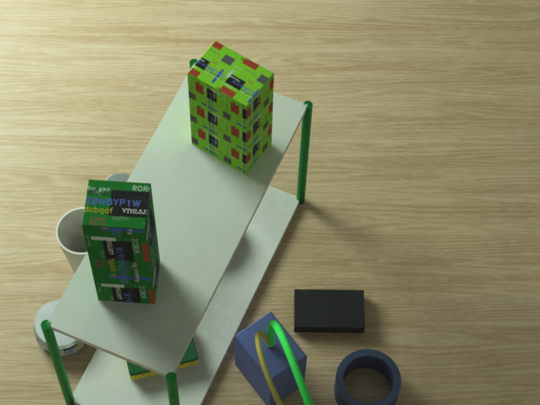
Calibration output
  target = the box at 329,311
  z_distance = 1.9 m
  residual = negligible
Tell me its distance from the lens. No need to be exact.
1.9 m

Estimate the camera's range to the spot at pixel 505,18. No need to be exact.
roughly 2.2 m

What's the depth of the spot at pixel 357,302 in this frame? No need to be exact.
roughly 1.9 m

